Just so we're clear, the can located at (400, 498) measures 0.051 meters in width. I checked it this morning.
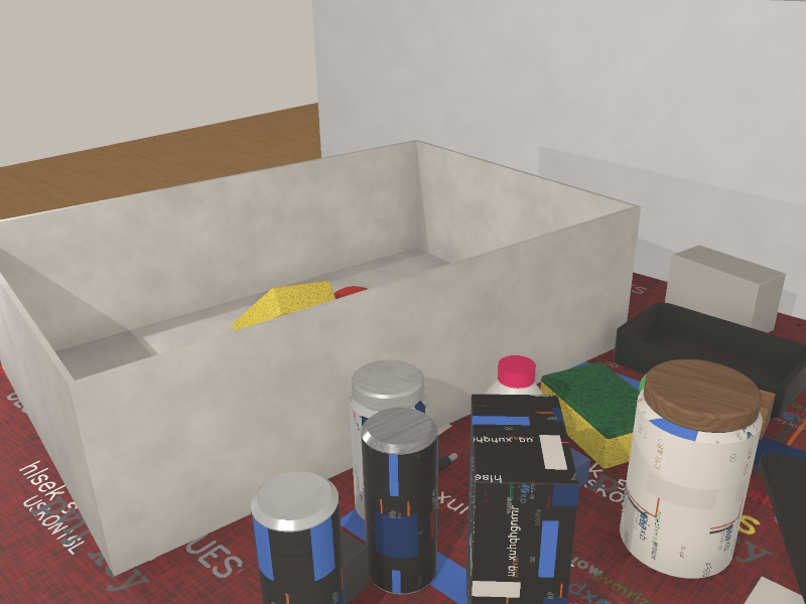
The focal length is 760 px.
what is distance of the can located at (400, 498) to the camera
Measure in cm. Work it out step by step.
Physical size = 5.1 cm (as stated)
Edges: (364, 500), (436, 500)
Apparent size = 436 − 364 = 72 px
Distance from the camera = focal length × physical size / apparent size = 760 × 5.1 / 72 = 53.8 cm
